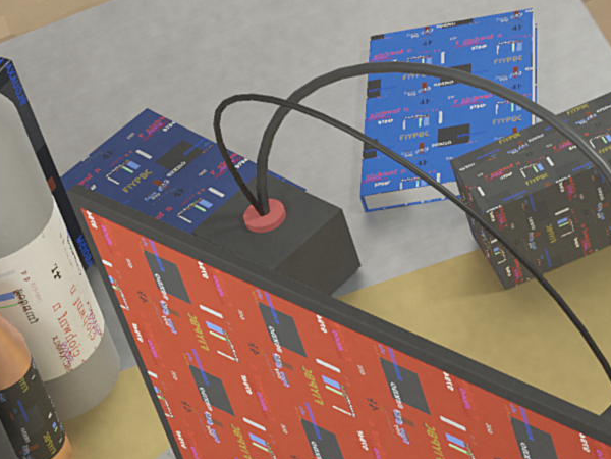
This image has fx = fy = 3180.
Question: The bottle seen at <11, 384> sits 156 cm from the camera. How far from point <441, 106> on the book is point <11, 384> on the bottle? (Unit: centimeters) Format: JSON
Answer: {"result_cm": 31}

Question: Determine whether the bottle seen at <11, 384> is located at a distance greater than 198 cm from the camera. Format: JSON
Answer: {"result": false}

